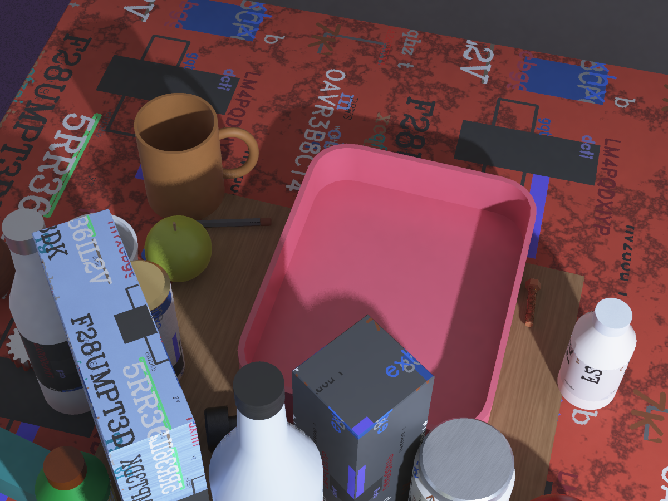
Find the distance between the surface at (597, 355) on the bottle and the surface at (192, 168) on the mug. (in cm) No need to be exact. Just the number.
40
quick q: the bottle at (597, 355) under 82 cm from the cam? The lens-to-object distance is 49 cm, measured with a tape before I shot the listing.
Yes
